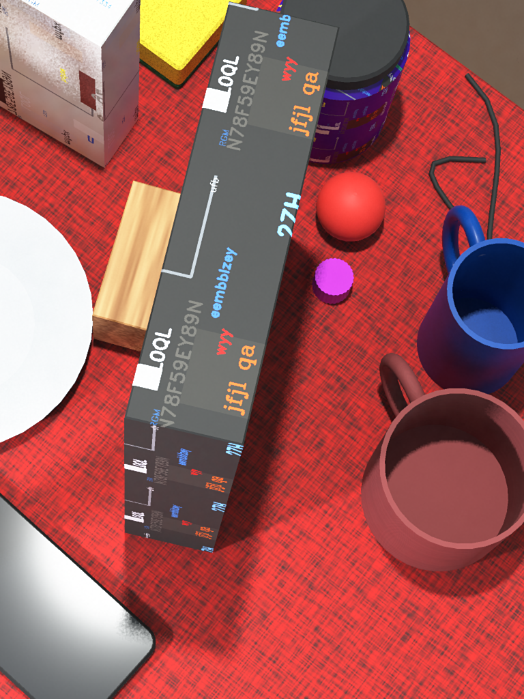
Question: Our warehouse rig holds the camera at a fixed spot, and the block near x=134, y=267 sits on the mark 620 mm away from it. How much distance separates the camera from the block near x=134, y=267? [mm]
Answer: 620 mm.

